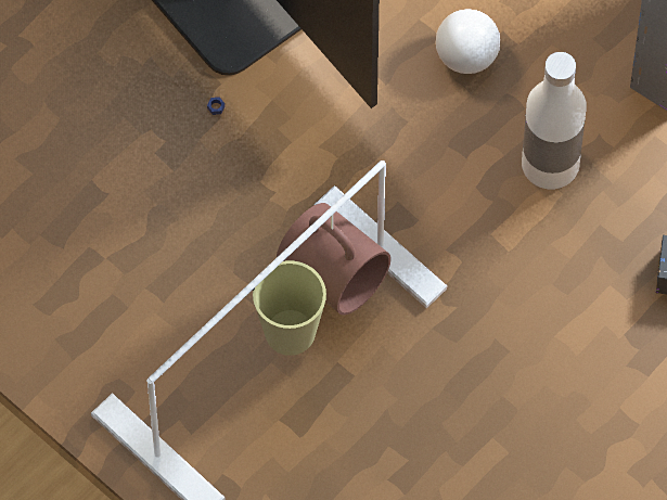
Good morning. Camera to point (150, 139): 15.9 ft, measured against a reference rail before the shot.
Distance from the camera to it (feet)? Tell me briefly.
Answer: 15.9 ft.
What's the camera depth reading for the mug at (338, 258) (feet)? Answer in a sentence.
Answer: That's 15.3 ft.
